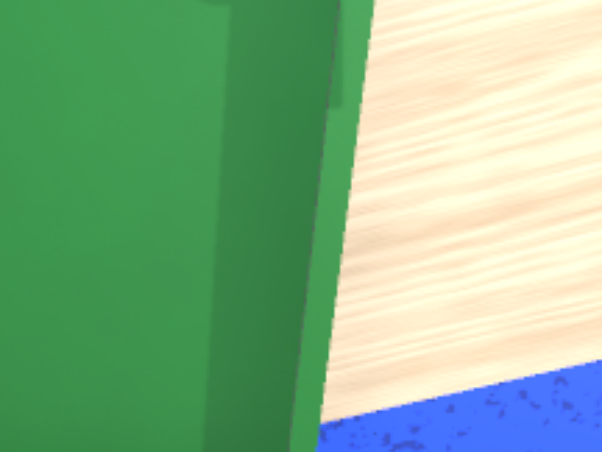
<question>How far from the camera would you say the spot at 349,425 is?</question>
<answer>about 30.9 cm</answer>
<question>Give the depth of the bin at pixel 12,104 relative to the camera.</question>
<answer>about 25.6 cm</answer>
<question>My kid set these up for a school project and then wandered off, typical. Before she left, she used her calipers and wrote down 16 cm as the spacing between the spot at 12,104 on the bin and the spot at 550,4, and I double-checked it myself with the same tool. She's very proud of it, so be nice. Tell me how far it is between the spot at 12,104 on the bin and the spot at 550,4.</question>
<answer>16 cm</answer>
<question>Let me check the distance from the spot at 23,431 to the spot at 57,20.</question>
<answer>about 14.8 cm</answer>
